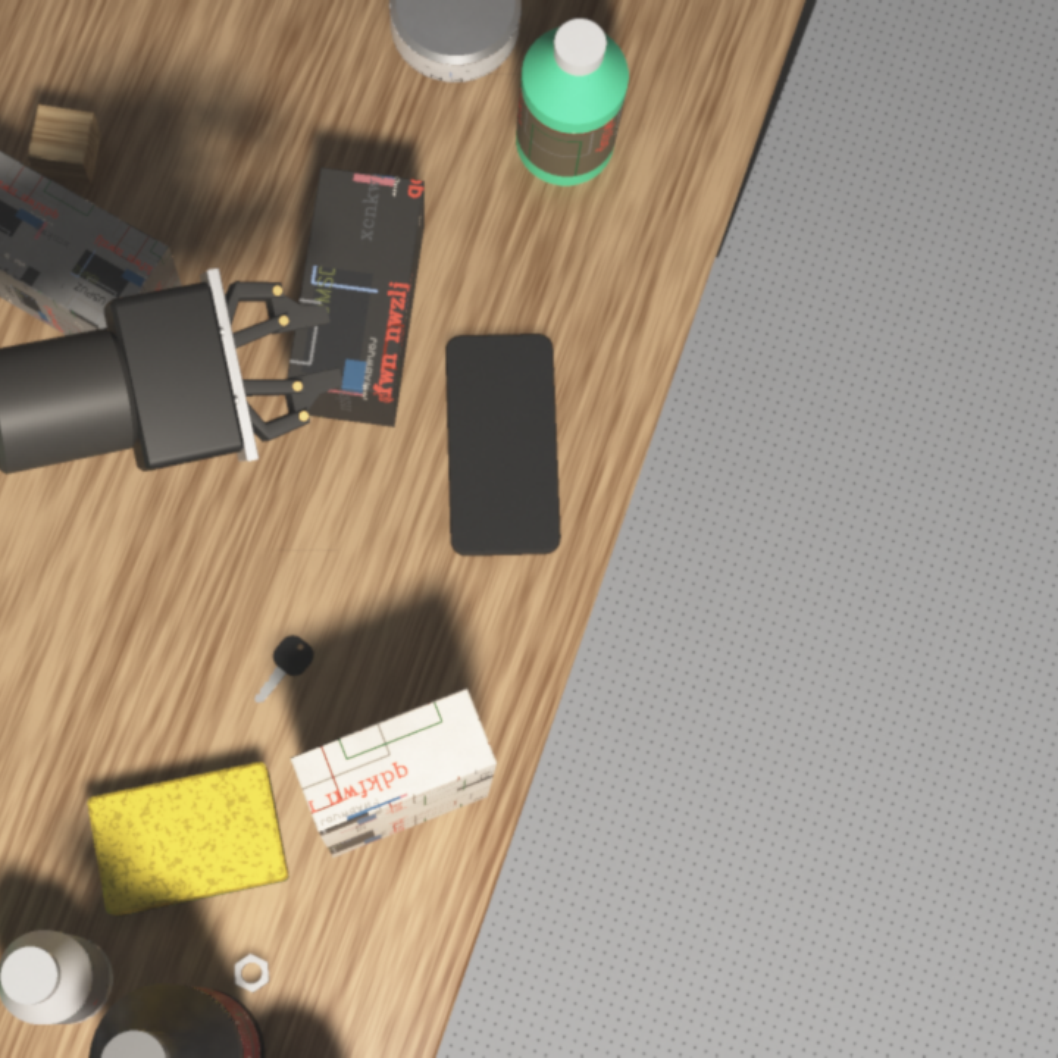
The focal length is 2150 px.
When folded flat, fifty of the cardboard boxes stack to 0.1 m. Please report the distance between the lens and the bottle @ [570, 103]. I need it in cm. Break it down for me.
True size: about 6.3 cm
Edges: (519, 95), (622, 108)
Size in pixels = sqrt((622 - 519)^2 + (108 - 95)^2) = 104 px
Depth = focal length * true size / size in pixels = 2150 * 6.3 / 104 = 130.2 cm
